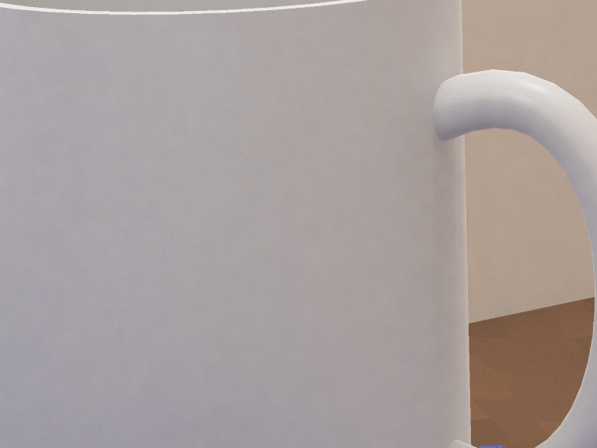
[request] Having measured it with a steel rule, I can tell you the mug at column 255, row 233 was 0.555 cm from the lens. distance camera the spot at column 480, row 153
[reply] ~3.695 metres
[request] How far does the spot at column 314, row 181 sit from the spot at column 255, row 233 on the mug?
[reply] ~0.013 metres
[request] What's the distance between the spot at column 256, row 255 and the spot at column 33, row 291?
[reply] ~0.04 metres
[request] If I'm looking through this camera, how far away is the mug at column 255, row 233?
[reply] Roughly 0.555 metres. The 0.555 cm figure must have the wrong number or unit.
